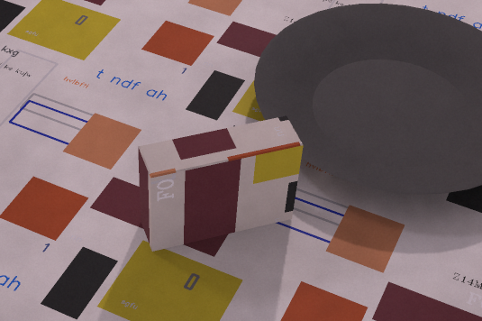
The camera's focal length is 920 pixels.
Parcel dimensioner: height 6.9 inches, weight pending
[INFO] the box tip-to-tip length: 3.6 inches
